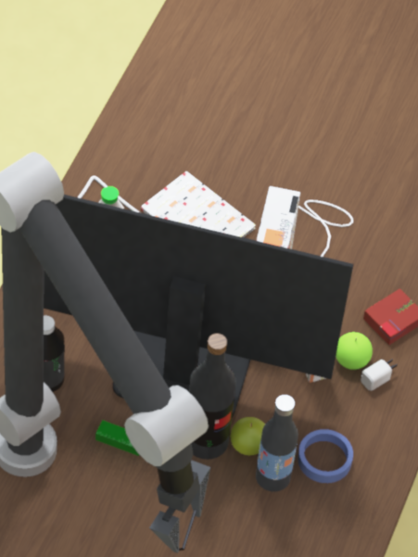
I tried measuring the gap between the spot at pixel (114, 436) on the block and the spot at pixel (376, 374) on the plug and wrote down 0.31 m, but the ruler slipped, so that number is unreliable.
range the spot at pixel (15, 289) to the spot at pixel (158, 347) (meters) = 0.61
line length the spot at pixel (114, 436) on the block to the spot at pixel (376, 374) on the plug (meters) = 0.47
